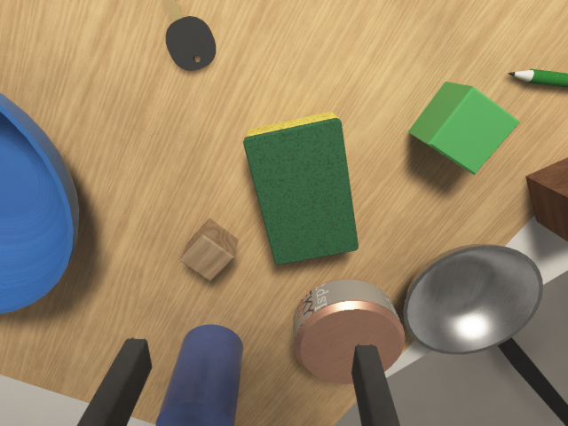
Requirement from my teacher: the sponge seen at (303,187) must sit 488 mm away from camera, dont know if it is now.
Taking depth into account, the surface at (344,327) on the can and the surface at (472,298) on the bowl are 115 mm apart.
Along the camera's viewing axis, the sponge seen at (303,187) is 213 mm out.
